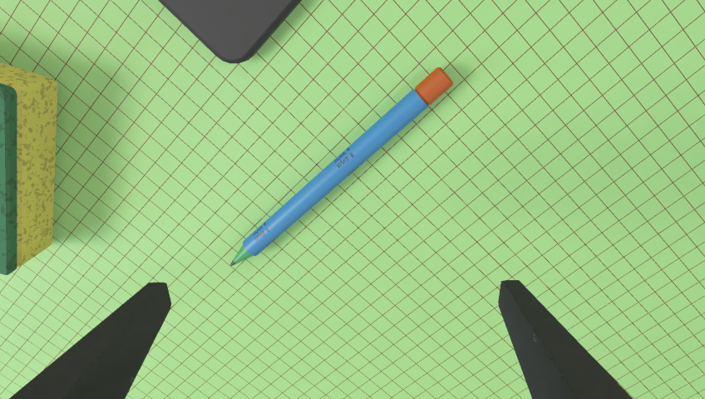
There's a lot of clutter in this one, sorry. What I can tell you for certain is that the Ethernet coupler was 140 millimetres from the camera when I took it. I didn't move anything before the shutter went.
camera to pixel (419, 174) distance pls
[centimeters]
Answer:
20.1 cm
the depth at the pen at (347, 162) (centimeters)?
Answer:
19.1 cm
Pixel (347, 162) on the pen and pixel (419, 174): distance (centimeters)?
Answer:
3.5 cm
